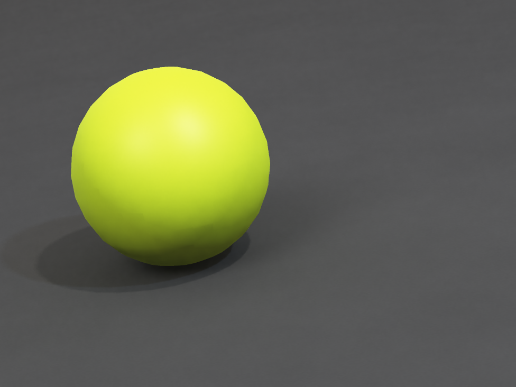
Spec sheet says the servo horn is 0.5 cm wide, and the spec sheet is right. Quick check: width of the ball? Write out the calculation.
Distance ≈ 37.9 cm
Edge pixels: (71, 166), (269, 166)
Size in the image = 269 - 71 = 198 px
Focal length ≈ 1160 px
Real size = distance * size in the image / focal length = 37.9 * 198 / 1160 = 6.5 cm
